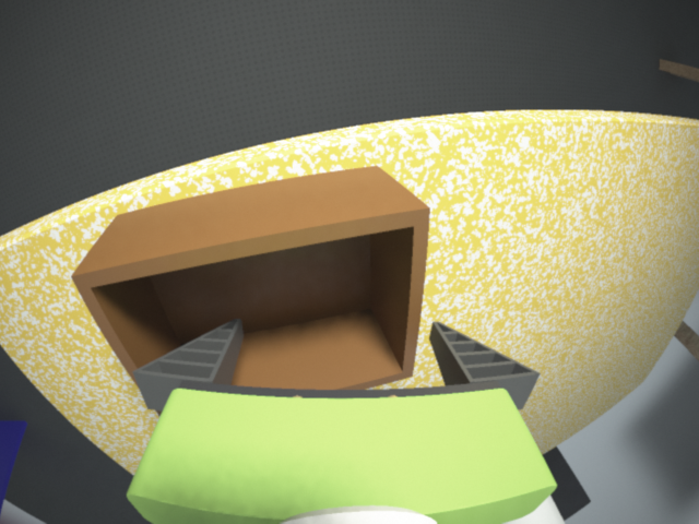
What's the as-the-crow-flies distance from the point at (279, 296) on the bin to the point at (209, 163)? 84 mm
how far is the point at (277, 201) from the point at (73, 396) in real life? 243 mm
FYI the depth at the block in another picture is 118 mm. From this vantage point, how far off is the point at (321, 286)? 193 mm
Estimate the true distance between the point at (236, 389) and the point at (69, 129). 1098 mm
